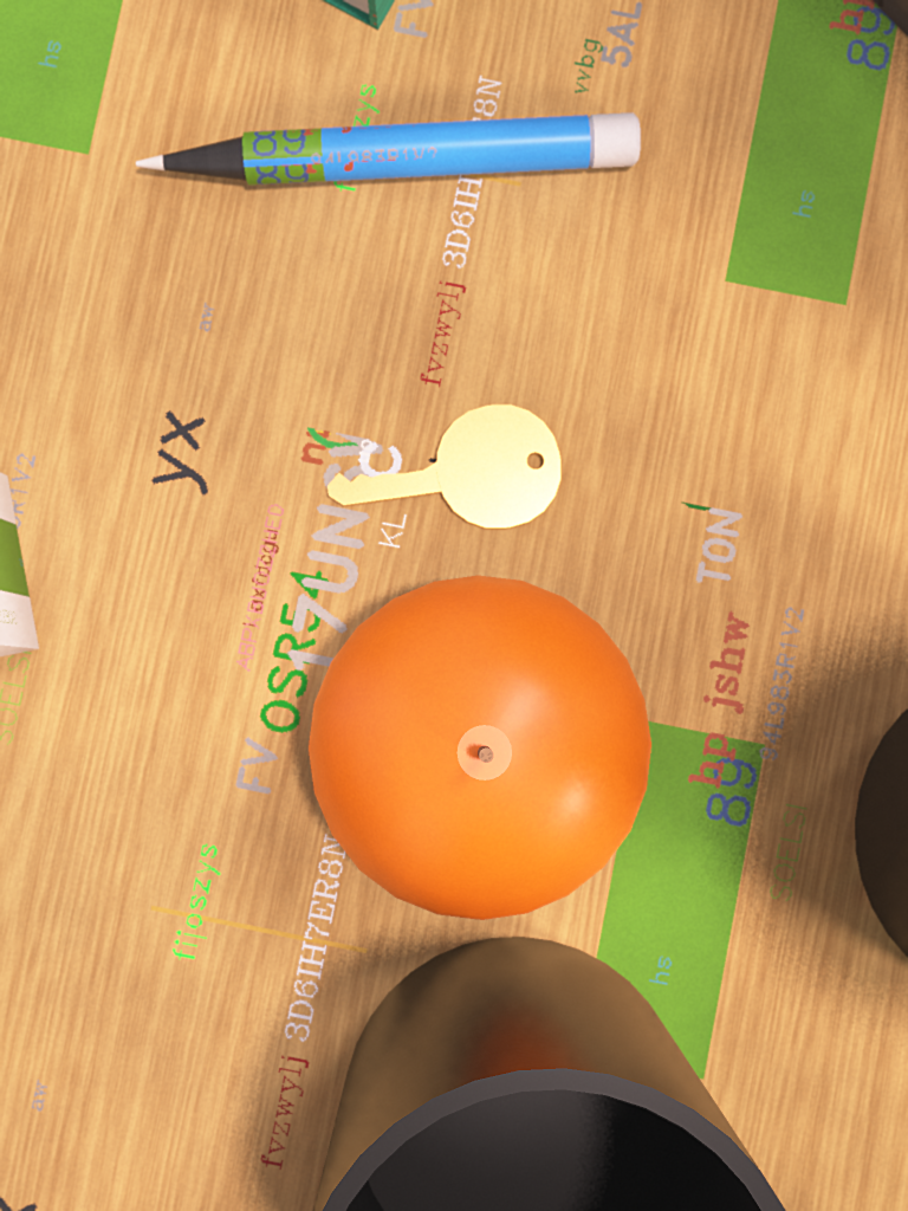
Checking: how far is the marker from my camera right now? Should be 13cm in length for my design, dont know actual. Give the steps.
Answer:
Physical span ≈ 11.2 cm
Opposite edges: (136, 163), (640, 139)
Span in the image = √((640 - 136)² + (163 - 139)²) = 505 px
Focal length ≈ 1350 px
Distance from the camera = focal length × physical span / span in the image = 1350 × 11.2 / 505 = 29.9 cm
